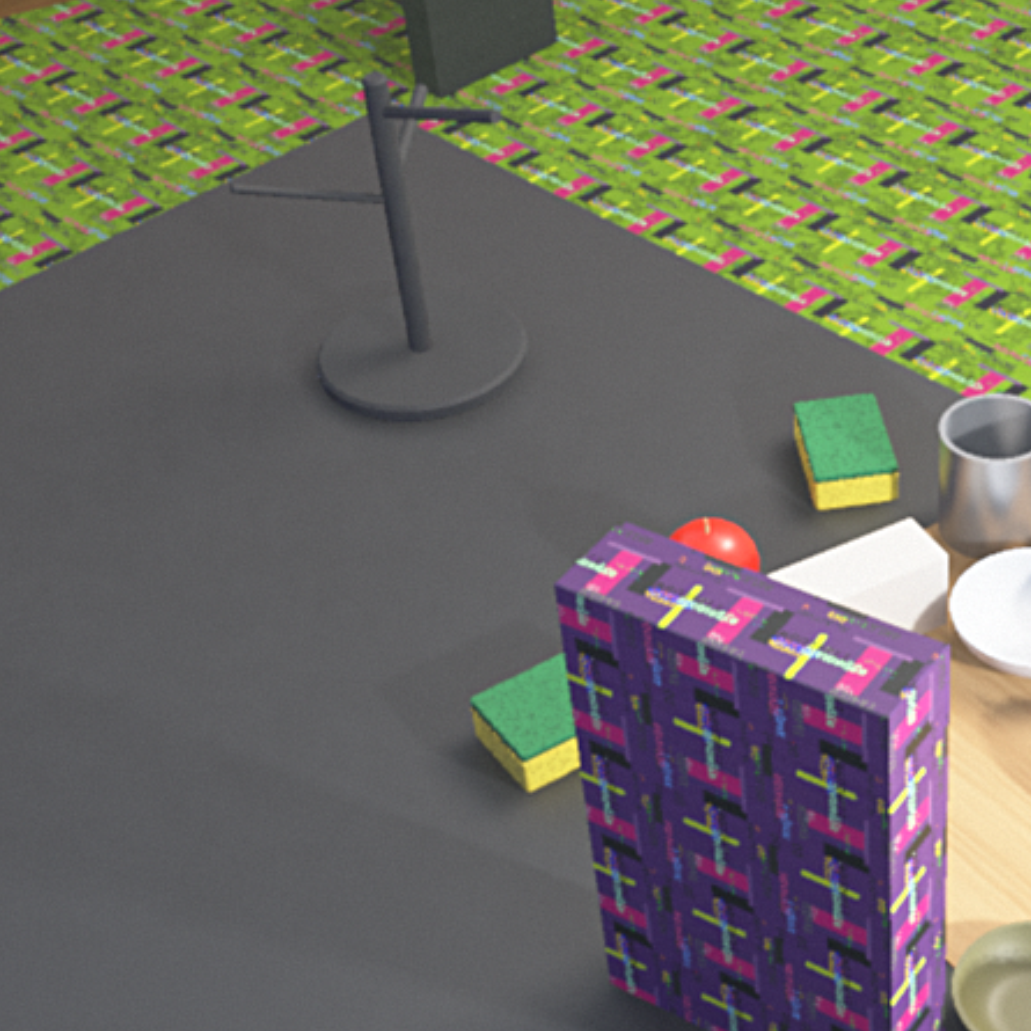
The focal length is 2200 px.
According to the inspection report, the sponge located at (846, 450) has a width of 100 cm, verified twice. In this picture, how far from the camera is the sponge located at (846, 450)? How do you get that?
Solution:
100 cm can't be right, so I'll go by the picture.
Actual size ~ 5.7 cm
Opposite edges: (803, 457), (888, 445)
Size in the image = sqrt((888 - 803)**2 + (457 - 445)**2) = 86 px
Distance from the camera = focal length * actual size / size in the image = 2200 * 5.7 / 86 = 145.8 cm
